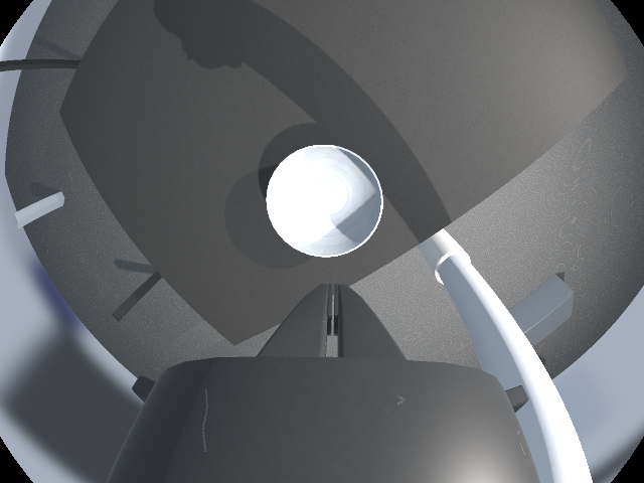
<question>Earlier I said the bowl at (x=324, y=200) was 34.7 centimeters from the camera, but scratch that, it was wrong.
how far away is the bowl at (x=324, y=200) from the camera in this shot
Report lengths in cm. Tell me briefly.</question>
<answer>Roughly 43.6 centimeters.</answer>
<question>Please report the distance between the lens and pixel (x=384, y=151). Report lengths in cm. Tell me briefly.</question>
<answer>The camera is 39.1 centimeters from pixel (x=384, y=151).</answer>
